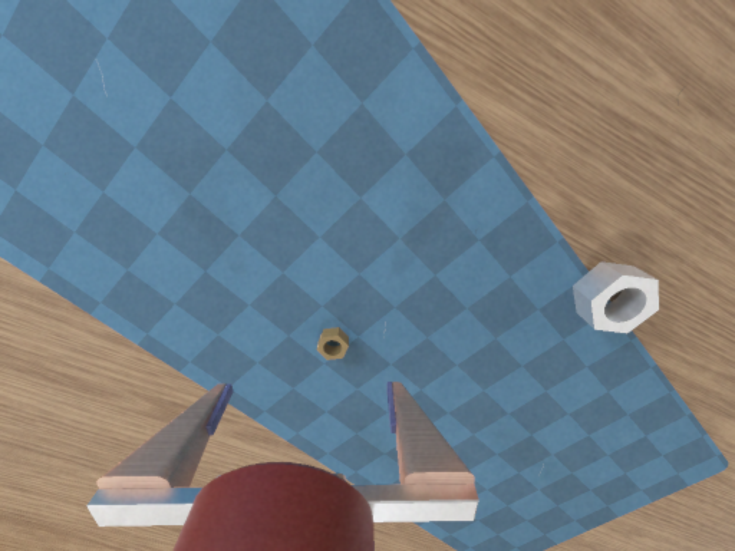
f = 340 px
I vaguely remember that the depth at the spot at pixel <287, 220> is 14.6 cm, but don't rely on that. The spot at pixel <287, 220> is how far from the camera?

Roughly 16.8 cm from the viewpoint.

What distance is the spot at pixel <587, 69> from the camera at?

About 14.3 cm.

